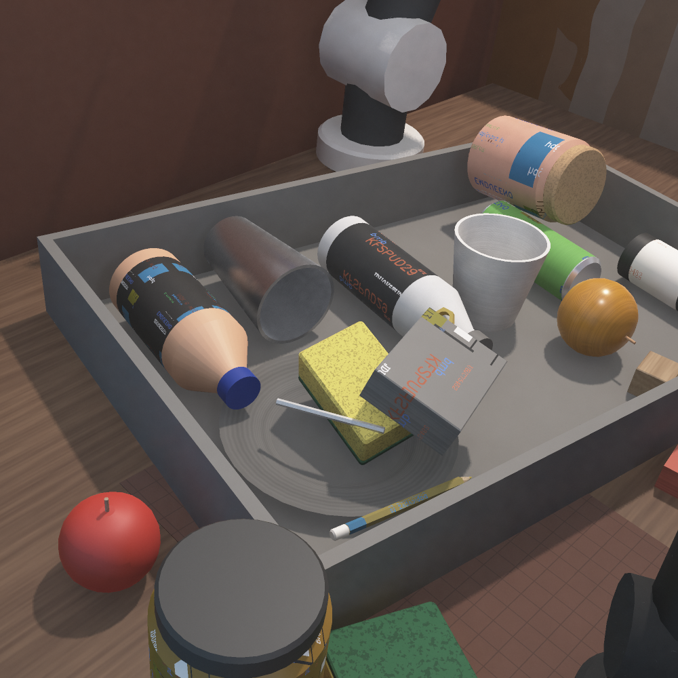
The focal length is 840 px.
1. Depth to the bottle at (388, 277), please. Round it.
74 cm.
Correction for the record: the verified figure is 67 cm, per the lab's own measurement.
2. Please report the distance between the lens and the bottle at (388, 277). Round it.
67 cm.
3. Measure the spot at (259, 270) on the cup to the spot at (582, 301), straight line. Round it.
25 cm.
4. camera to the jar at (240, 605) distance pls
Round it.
34 cm.
